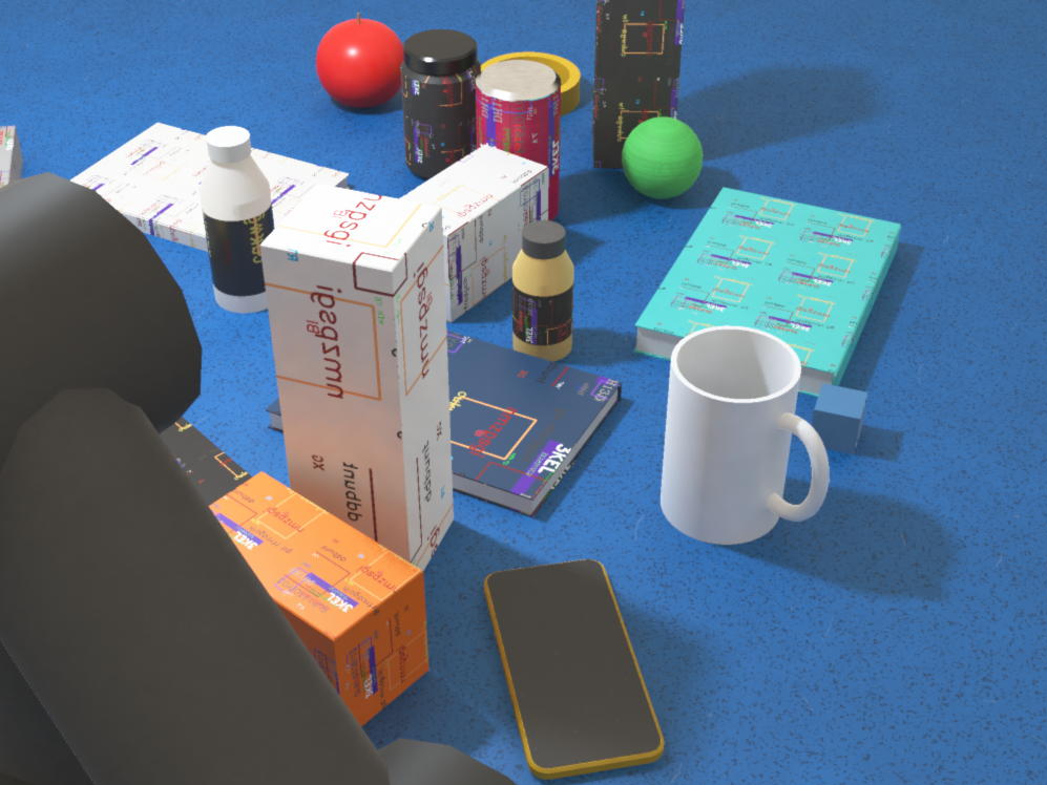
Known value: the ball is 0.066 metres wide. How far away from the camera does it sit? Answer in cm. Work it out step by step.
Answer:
True size = 6.6 cm (as stated)
Opposite edges: (633, 186), (690, 129)
Size in pixels = √((690 - 633)² + (186 - 129)²) = 81 px
Focal length ≈ 1500 px
Distance from the camera = focal length × true size / size in pixels = 1500 × 6.6 / 81 = 122.2 cm
